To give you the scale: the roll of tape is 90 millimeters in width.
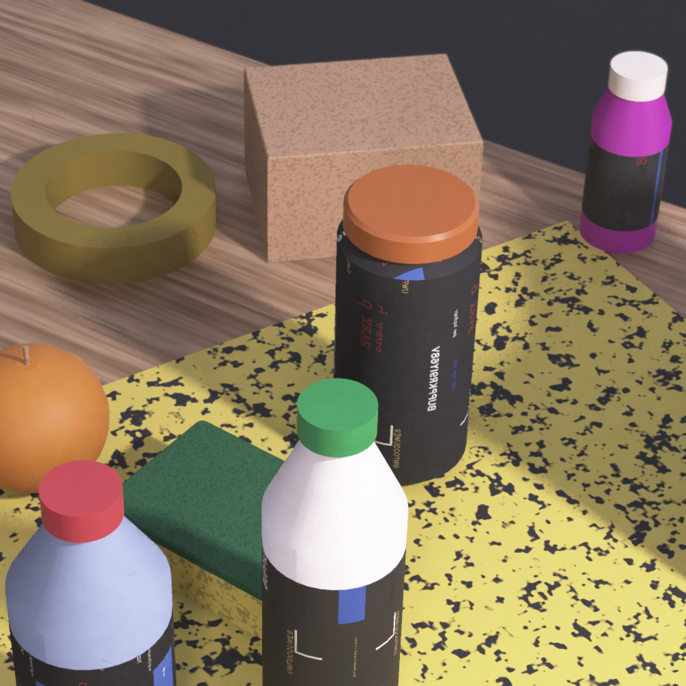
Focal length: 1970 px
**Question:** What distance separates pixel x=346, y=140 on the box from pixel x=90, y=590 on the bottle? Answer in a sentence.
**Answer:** In the real scene, pixel x=346, y=140 on the box and pixel x=90, y=590 on the bottle are separated by 330 millimeters, point to point.

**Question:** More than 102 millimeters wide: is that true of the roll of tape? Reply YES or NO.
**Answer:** NO

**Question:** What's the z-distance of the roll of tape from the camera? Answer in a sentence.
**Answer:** The scene depth at the roll of tape is 856 millimeters.

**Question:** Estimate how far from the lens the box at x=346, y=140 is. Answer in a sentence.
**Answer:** Along the camera's viewing axis, the box at x=346, y=140 is 858 millimeters out.

